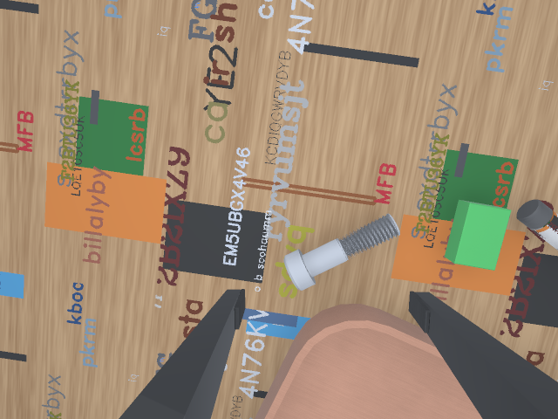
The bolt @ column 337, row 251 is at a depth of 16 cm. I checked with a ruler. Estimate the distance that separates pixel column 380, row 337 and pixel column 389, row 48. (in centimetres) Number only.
14
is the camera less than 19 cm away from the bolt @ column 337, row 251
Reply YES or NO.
YES
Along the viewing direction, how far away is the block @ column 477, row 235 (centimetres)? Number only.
16
